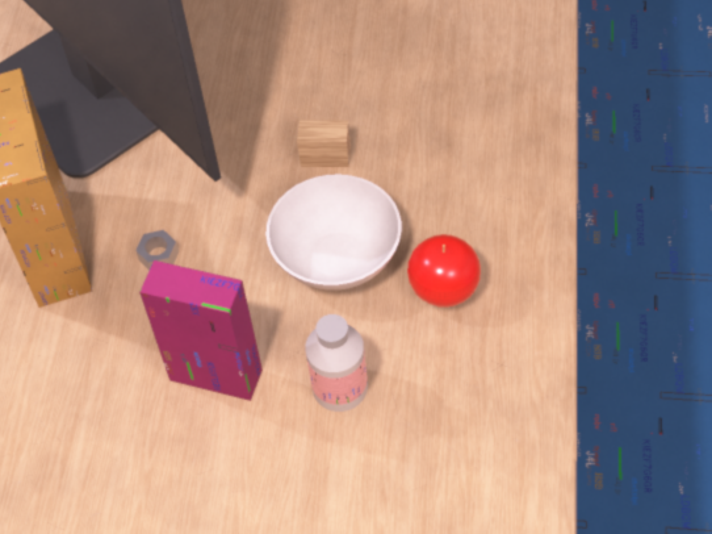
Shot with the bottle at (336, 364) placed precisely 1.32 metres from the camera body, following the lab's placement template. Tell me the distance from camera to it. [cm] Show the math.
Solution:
Depth ≈ 132.0 cm (as stated)
Answer: 132.0 cm
